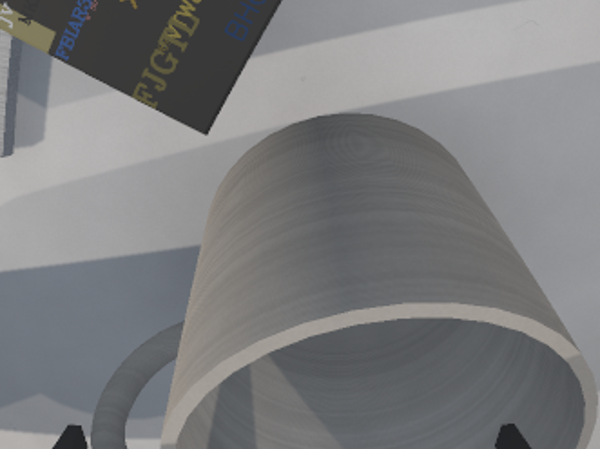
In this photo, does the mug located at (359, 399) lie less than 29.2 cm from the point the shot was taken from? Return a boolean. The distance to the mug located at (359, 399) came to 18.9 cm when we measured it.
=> True.
